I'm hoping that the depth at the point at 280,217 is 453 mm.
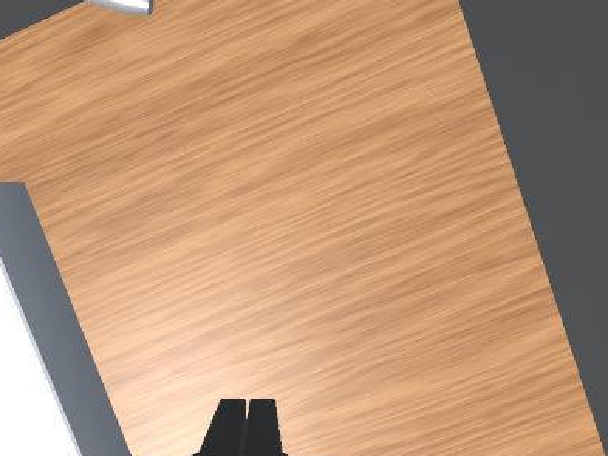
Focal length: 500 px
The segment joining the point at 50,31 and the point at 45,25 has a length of 2 mm.
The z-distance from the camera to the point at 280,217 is 173 mm.
